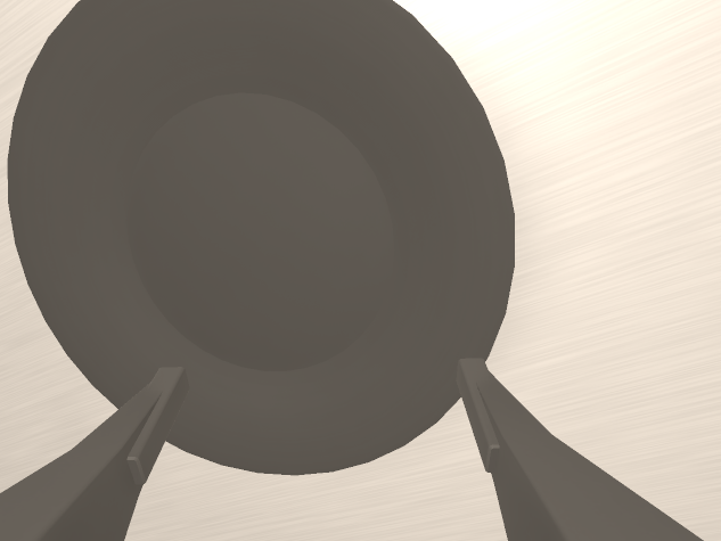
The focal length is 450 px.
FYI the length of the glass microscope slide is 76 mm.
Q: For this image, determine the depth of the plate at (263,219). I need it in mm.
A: 228 mm.
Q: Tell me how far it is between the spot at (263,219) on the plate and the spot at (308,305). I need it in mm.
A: 50 mm.
